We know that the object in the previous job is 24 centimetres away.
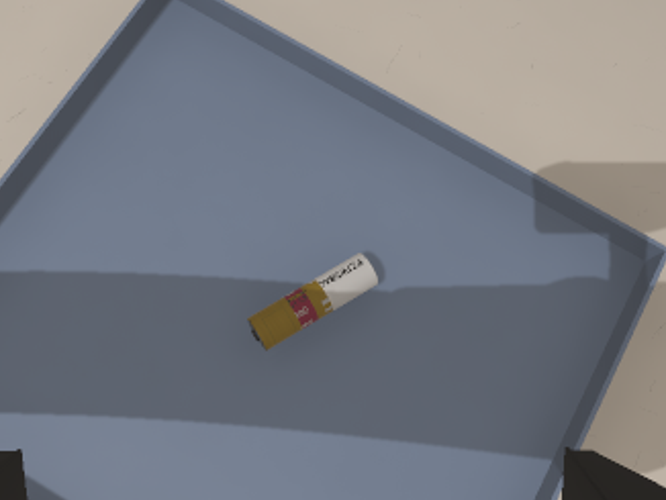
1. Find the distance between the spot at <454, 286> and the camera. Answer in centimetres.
35.1 centimetres
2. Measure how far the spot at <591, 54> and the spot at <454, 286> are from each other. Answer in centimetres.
16.7 centimetres
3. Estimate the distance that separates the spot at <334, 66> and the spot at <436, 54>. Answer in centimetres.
6.9 centimetres
